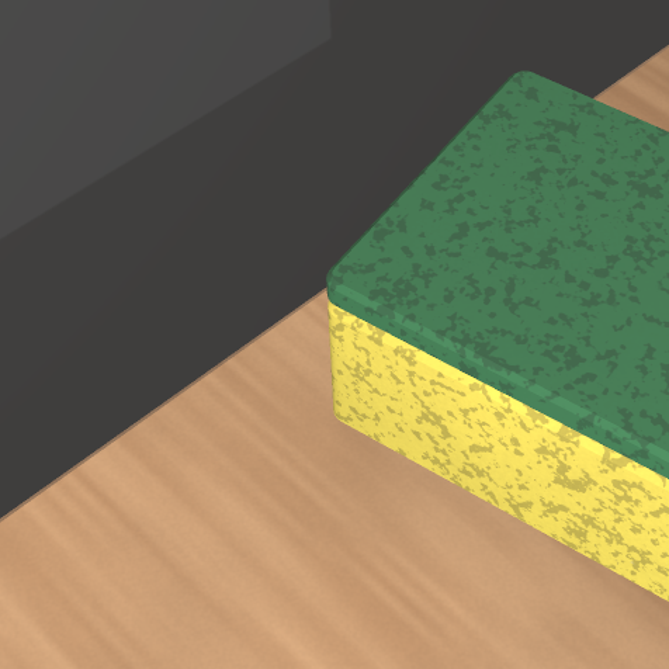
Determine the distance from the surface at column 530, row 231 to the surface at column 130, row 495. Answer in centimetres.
8.5 cm
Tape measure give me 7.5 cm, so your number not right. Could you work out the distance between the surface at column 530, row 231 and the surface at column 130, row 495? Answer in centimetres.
Straight line: 7.5 cm.
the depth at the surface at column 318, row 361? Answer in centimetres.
It's 25.1 cm away.
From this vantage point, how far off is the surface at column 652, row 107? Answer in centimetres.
28.9 cm from the camera.
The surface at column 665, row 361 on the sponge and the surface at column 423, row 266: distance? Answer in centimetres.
It comes to 3.8 cm.
